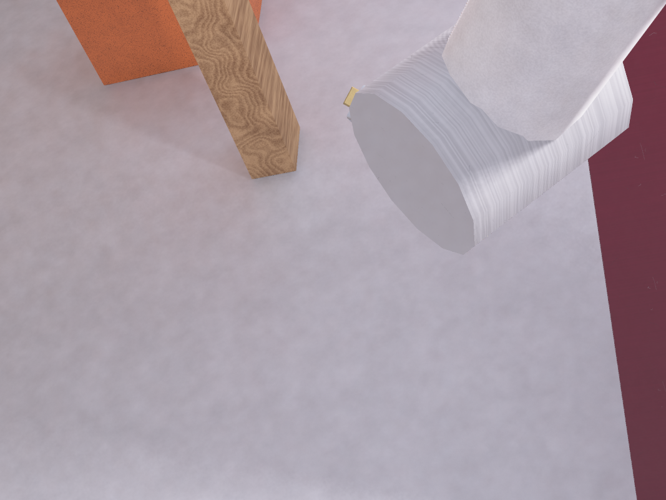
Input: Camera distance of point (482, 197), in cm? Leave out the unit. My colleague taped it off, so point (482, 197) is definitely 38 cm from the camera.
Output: 38
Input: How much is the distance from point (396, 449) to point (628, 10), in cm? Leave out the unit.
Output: 145
